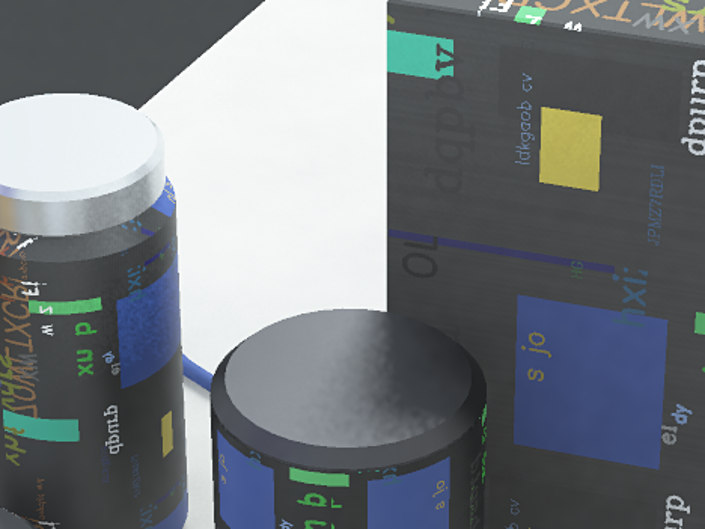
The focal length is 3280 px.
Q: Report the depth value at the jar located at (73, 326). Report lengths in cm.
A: 92.5 cm
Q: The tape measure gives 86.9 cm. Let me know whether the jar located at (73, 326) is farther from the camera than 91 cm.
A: No
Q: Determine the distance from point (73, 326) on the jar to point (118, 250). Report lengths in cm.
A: 2.4 cm
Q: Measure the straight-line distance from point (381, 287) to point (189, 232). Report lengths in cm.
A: 7.1 cm
